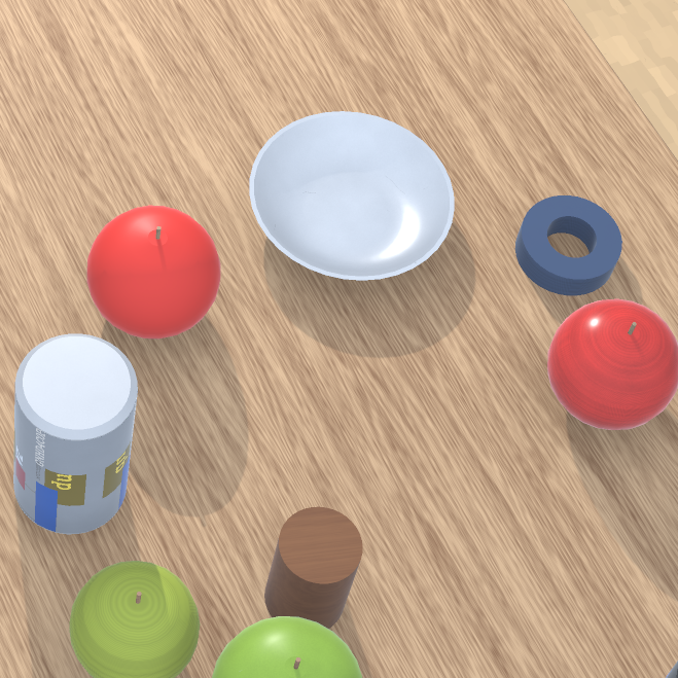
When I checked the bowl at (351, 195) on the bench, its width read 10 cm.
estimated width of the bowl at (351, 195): 10 cm.
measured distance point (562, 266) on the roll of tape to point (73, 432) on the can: 28.6 cm.
